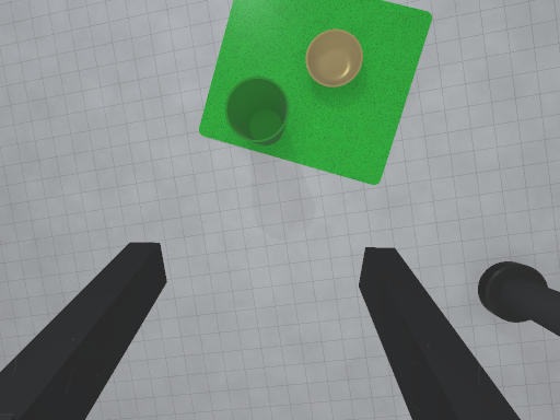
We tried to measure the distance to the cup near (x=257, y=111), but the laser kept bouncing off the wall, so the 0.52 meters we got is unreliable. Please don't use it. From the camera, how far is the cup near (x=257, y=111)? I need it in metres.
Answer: 0.44 meters.
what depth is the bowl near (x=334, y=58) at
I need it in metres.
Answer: 0.43 meters.
